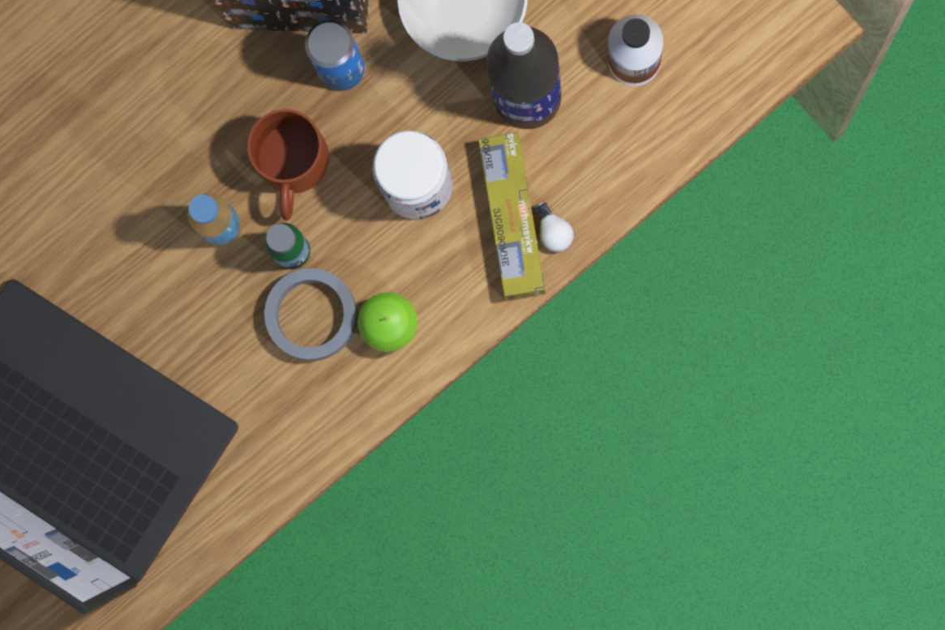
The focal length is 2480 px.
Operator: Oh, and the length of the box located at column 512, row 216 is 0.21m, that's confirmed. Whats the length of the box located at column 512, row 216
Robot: It's 0.21m long.
